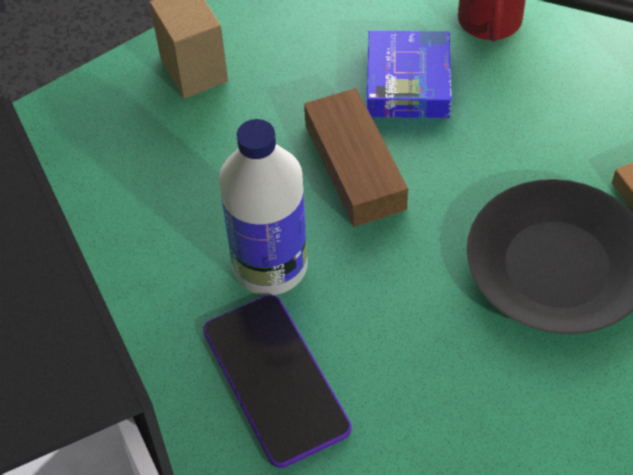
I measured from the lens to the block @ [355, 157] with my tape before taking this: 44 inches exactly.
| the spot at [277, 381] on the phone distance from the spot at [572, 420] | 10 inches |
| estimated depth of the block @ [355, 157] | 44 inches |
